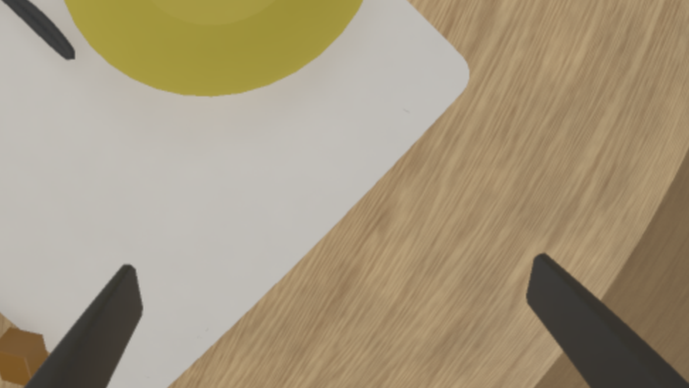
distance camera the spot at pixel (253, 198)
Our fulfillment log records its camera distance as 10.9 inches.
10.9 inches

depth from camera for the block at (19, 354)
10.5 inches

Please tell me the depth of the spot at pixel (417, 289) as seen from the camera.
12.3 inches

